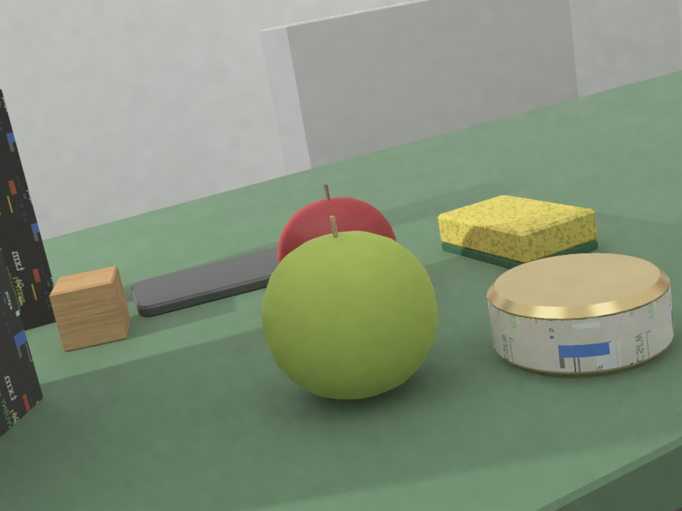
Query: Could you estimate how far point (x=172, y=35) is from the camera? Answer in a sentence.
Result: In camera coordinates, point (x=172, y=35) has a depth of 2.747 m.
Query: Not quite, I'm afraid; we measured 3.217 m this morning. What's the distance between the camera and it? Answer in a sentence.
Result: The camera is separated from point (x=172, y=35) by 3.217 m.
